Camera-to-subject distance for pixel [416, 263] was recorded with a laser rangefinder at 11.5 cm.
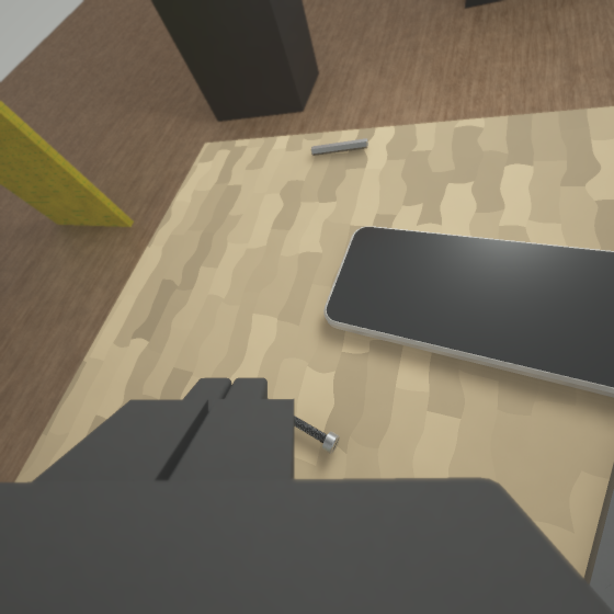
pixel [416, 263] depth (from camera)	11.5 cm.
